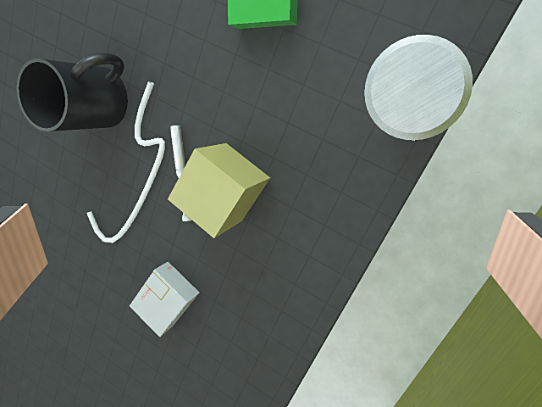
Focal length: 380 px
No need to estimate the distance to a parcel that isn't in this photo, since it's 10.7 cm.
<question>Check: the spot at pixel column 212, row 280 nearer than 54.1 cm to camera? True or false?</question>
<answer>true</answer>
